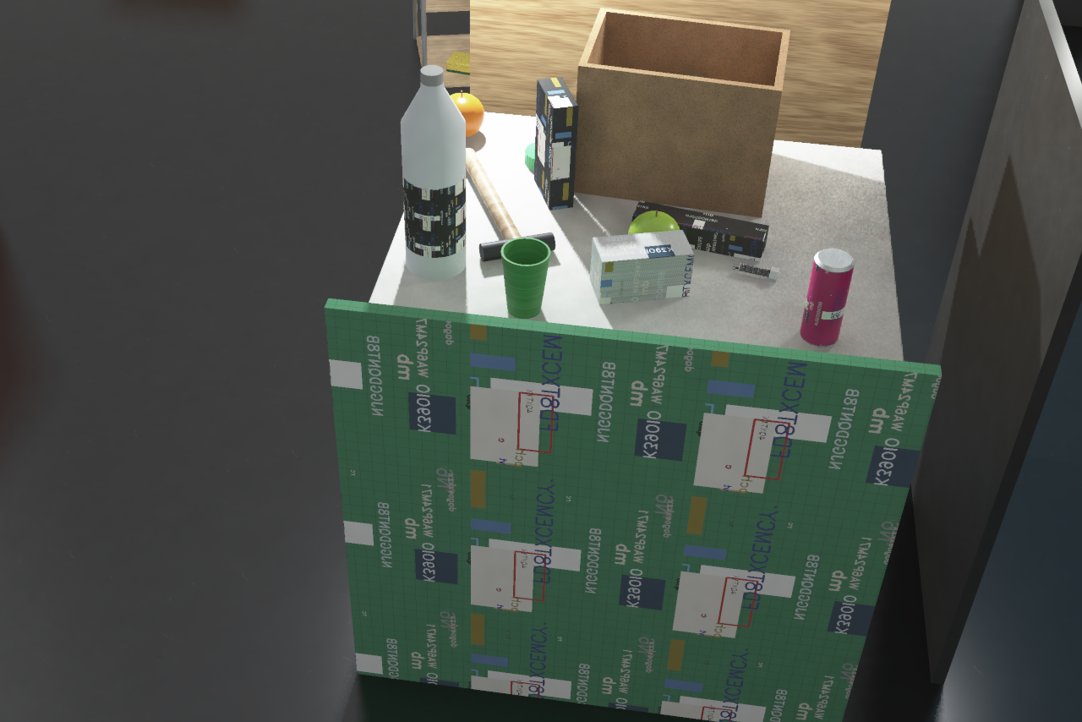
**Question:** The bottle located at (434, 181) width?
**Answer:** 0.09 metres

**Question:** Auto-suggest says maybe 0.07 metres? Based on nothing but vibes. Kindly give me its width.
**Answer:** 0.09 metres

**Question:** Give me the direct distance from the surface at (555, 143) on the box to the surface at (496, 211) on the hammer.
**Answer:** 0.14 metres

